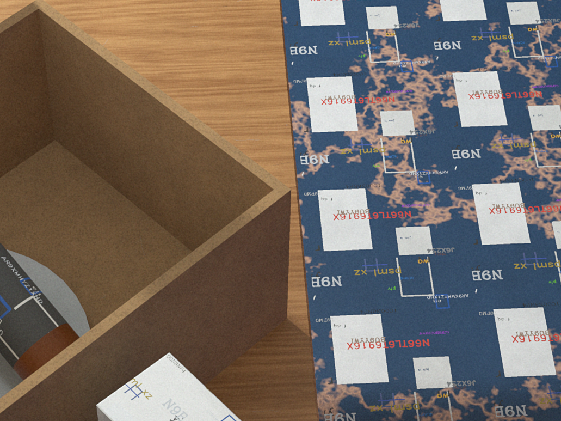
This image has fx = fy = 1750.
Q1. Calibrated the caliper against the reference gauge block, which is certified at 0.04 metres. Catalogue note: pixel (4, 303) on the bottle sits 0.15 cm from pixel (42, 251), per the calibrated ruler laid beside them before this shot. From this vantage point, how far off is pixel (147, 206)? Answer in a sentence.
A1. The depth is 1.54 metres.

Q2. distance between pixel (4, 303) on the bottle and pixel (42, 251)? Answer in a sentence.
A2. About 0.15 metres, going by the photo. Is 0.15 cm a typo?

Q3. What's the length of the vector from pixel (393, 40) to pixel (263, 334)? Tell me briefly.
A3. Approximately 1.21 metres.

